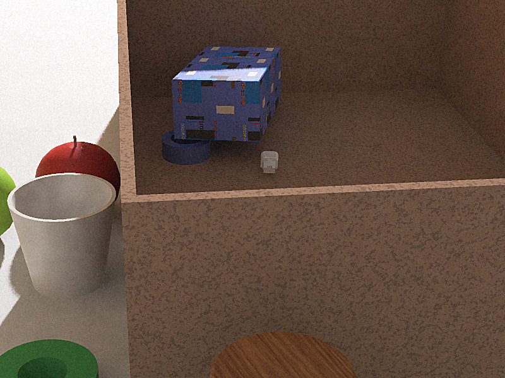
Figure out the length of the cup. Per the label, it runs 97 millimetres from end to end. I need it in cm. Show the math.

Actual span ≈ 9.7 cm (given)
Answer: 9.7 cm
